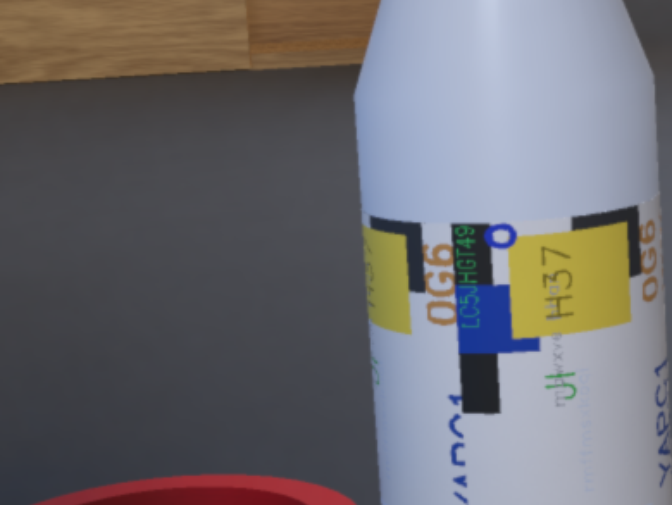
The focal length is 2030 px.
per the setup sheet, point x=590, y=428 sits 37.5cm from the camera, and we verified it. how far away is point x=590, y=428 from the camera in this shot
37.5cm

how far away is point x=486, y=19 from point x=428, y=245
4.3cm

